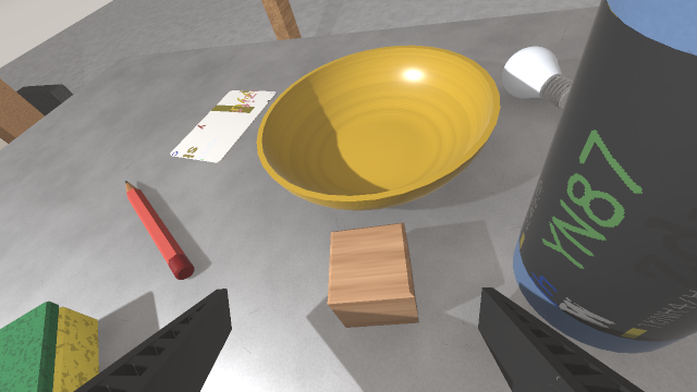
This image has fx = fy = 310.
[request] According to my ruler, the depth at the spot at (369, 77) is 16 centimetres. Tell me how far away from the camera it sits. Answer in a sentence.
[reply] That's 16 centimetres.
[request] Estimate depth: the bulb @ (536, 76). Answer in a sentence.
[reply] It's 12.9 centimetres away.
